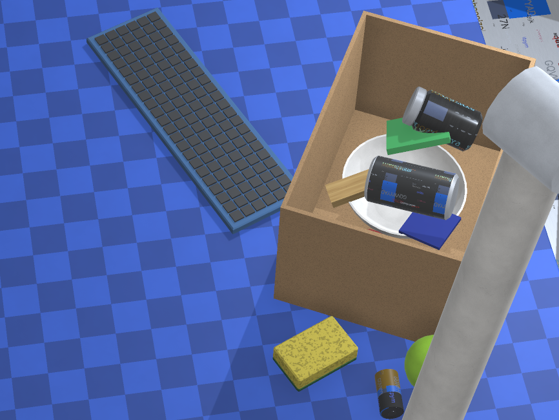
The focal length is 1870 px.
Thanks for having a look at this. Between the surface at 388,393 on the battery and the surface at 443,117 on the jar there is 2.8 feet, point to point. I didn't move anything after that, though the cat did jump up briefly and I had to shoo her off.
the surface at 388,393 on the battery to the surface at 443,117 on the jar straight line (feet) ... 2.8
